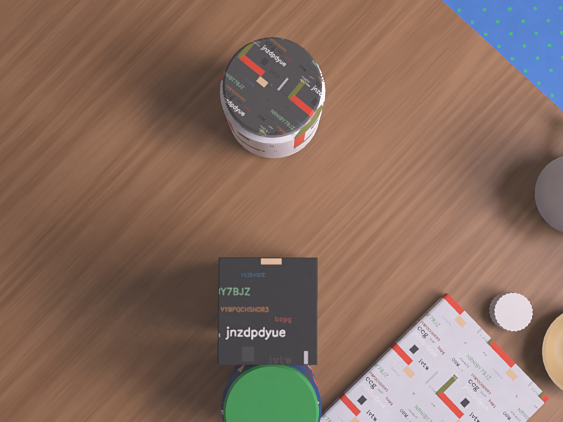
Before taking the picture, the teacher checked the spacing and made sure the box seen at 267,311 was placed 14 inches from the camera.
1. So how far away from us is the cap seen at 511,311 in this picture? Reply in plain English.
20 inches.
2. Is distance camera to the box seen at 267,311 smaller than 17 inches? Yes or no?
Yes.
